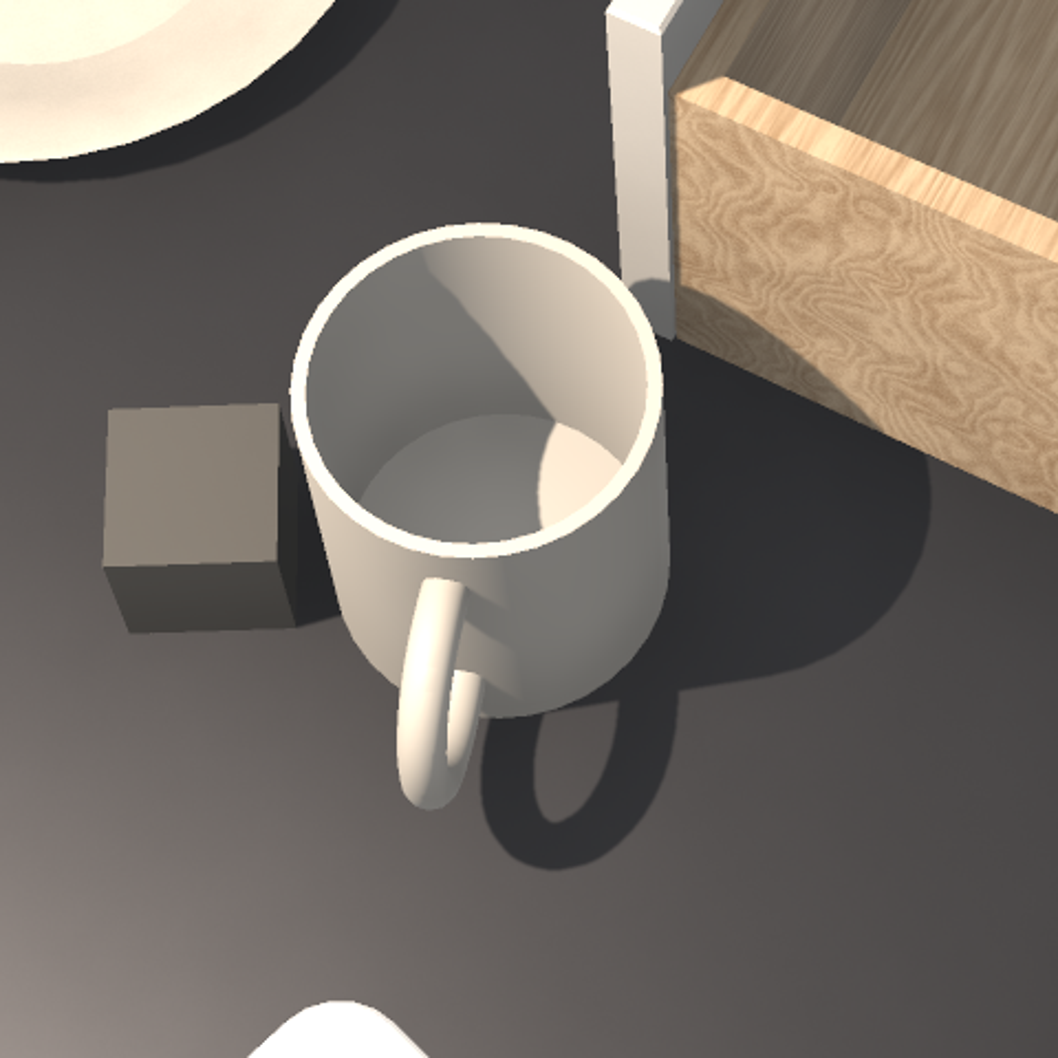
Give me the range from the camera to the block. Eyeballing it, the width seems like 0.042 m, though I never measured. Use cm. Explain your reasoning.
Physical span ≈ 4.4 cm
Edge pixels: (104, 519), (296, 519)
Apparent span = 296 − 104 = 192 px
Focal length ≈ 3610 px
Distance from the camera = focal length × physical span ÷ apparent span = 3610 × 4.4 ÷ 192 = 82.7 cm
